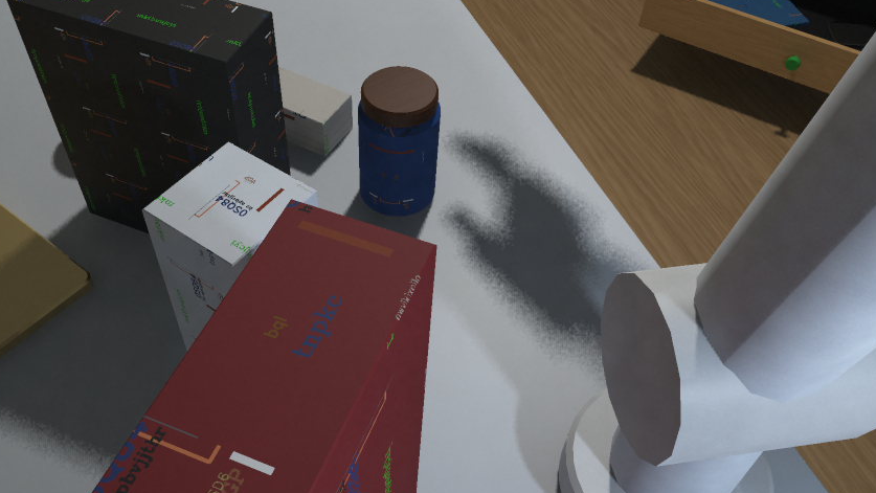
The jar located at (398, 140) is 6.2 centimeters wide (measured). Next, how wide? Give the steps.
Physical size = 6.2 cm (your figure)
Answer: 6.2 cm
